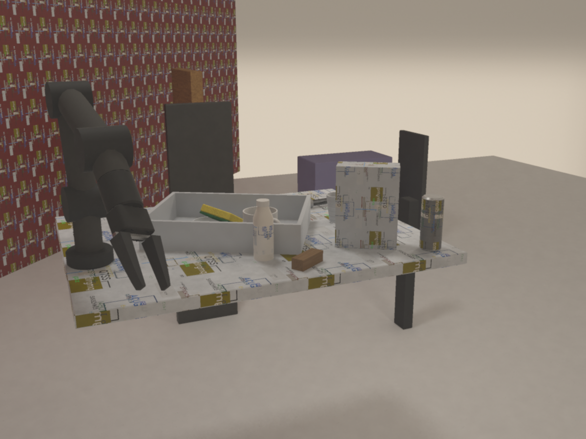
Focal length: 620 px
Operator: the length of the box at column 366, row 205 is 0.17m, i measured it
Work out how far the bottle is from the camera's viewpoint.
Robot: 1.14m.
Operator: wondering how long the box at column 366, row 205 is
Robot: 0.17m.
